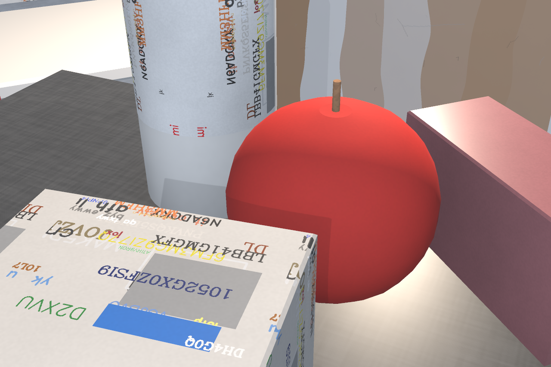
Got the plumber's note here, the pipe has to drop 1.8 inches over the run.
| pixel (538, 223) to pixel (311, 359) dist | 3.2 inches |
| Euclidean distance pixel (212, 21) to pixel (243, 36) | 0.5 inches |
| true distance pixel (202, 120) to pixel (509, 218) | 4.6 inches |
